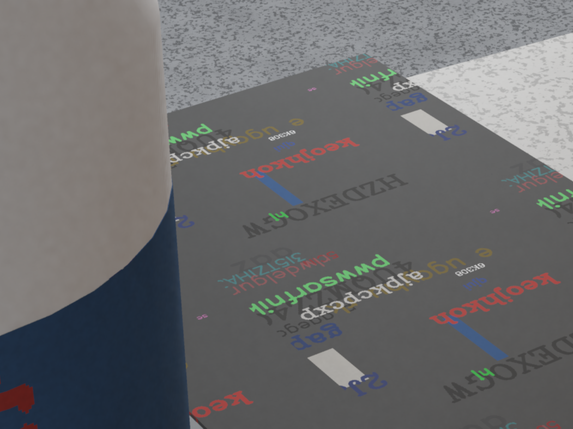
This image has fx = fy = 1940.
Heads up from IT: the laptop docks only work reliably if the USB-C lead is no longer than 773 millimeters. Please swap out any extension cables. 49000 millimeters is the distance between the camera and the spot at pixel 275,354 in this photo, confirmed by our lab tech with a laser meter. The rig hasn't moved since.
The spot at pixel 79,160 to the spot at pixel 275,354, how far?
209 millimeters
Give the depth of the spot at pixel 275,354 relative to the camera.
I think there's been a mix-up: it looks like 398 millimeters, not 49000 millimeters.
